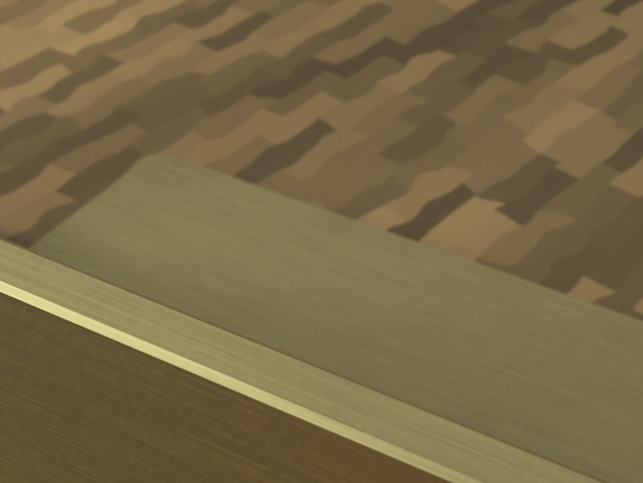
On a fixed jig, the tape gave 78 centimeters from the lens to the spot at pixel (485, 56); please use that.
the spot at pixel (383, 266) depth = 63 centimeters
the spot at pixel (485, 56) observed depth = 78 centimeters
